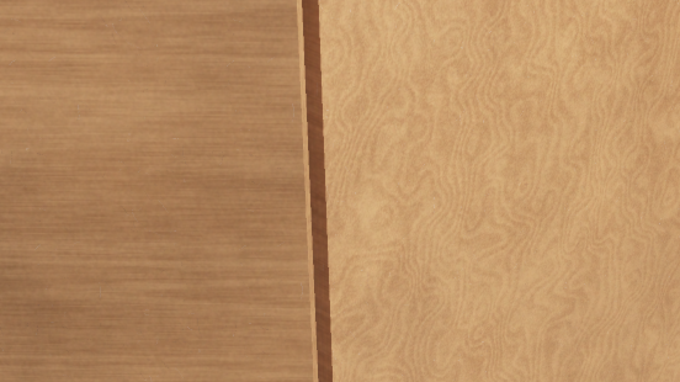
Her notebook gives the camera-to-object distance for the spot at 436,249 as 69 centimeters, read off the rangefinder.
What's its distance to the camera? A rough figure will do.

69 centimeters

